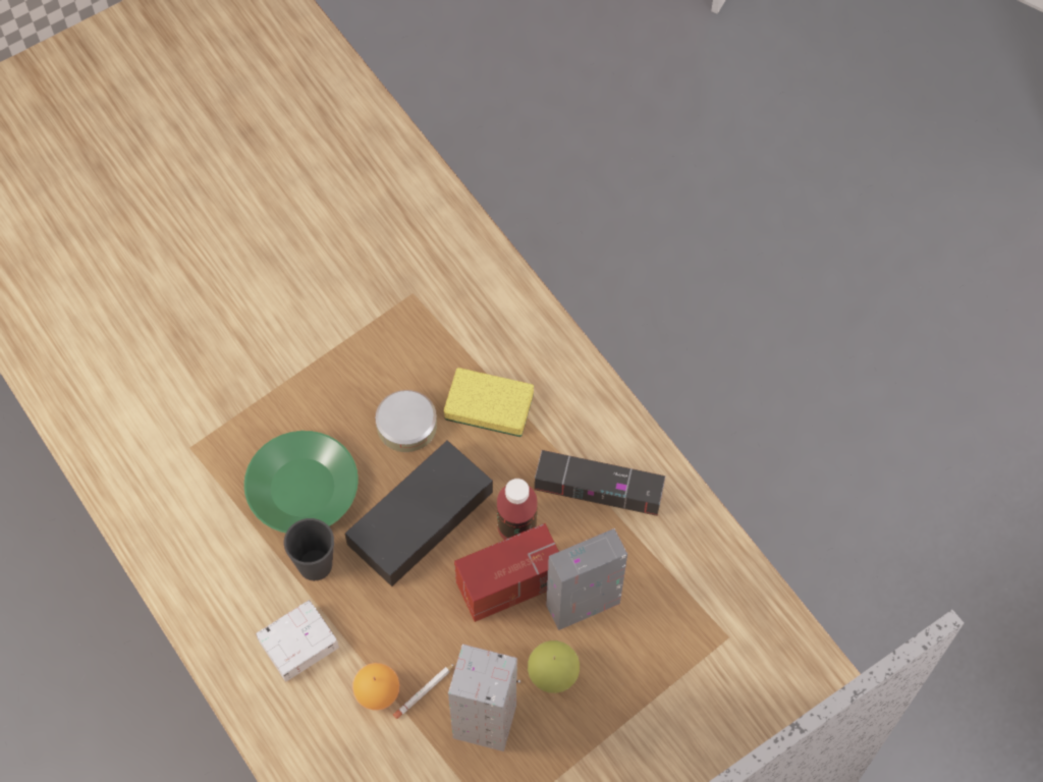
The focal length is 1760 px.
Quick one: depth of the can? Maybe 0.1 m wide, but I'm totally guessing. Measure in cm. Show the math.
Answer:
Physical span ≈ 8.4 cm
Edges: (376, 421), (436, 421)
Span in pixels = 436 − 376 = 60 px
Depth = focal length × physical span / span in pixels = 1760 × 8.4 / 60 = 246.4 cm
